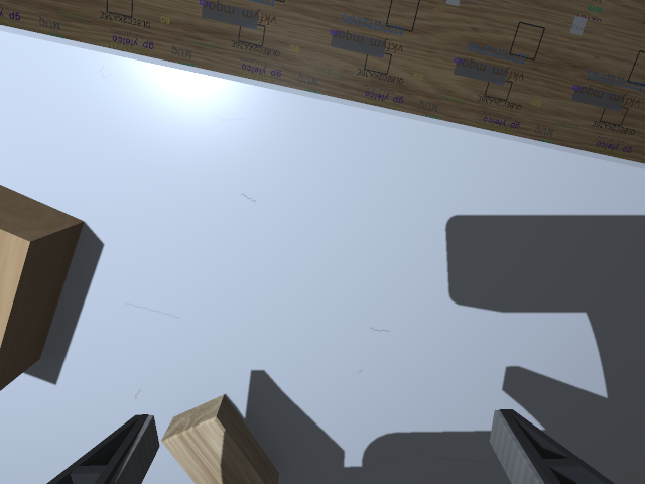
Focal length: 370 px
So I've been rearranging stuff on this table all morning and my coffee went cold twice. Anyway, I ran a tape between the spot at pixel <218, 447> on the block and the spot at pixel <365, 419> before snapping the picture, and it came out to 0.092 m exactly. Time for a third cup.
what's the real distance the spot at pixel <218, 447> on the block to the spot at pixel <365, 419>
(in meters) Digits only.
0.092
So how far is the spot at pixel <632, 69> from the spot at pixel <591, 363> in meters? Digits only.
1.547
